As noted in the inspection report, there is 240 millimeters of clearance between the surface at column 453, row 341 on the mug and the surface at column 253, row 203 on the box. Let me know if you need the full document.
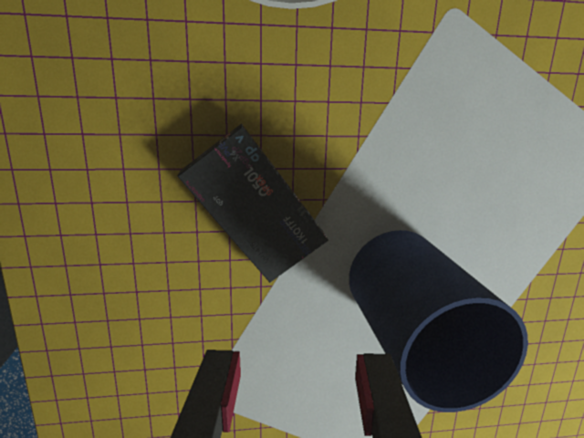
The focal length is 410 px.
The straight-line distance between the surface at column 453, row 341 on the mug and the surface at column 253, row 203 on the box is 240 millimeters.
